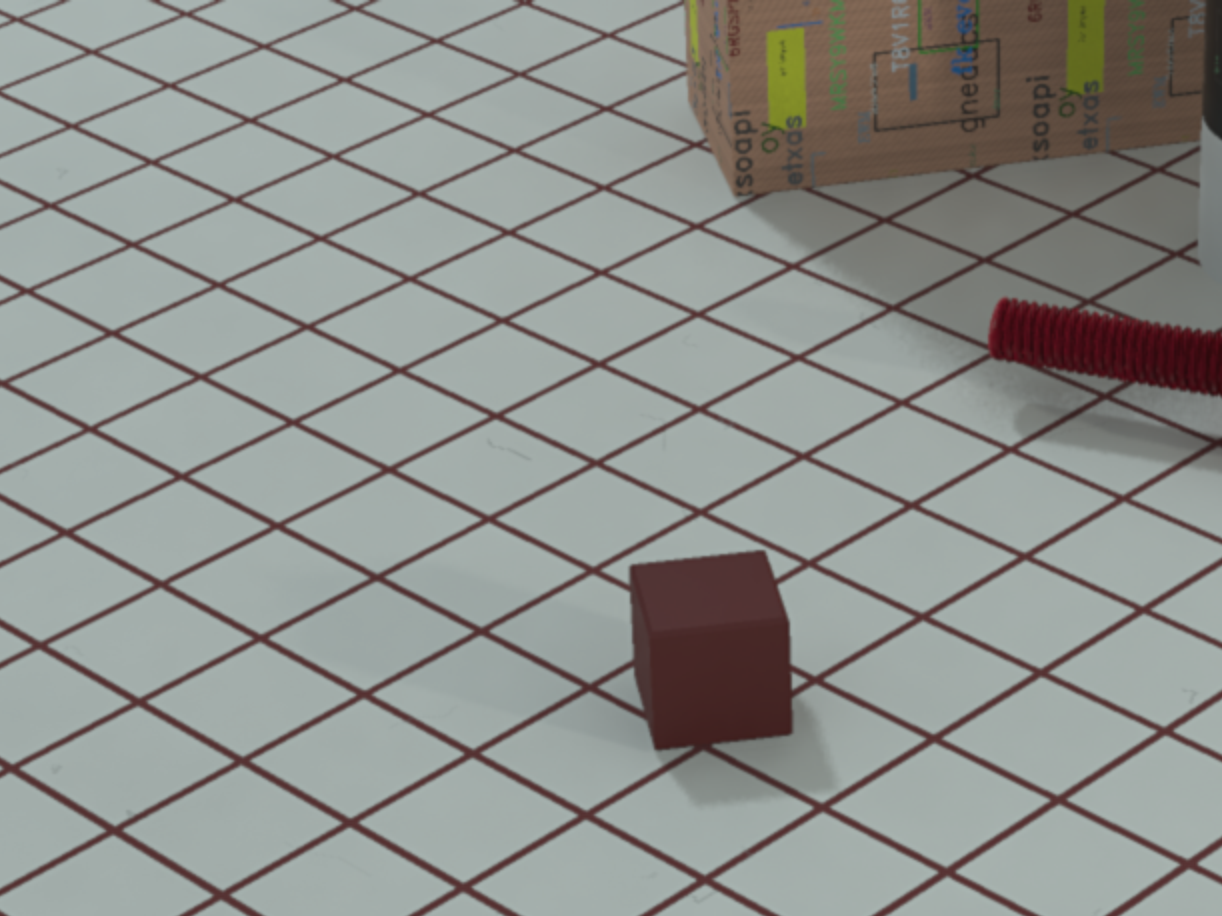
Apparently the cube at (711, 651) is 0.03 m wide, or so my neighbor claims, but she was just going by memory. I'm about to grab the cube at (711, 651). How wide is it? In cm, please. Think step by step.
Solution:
Distance ≈ 91.9 cm
Endpoints: (634, 658), (789, 641)
Apparent span = √((789 - 634)² + (658 - 641)²) = 156 px
Focal length ≈ 4330 px
Physical span = distance × apparent span / focal length = 91.9 × 156 / 4330 = 3.3 cm
